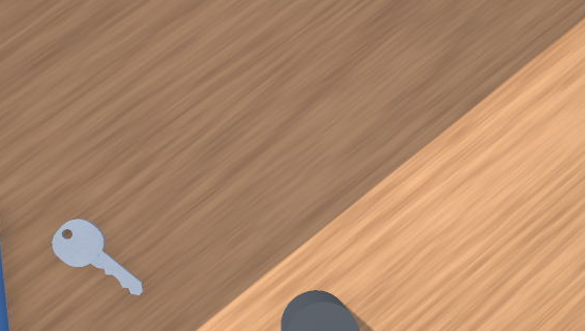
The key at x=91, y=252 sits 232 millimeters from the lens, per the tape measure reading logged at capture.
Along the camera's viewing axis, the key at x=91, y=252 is 232 millimeters out.
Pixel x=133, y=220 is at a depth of 237 millimeters.
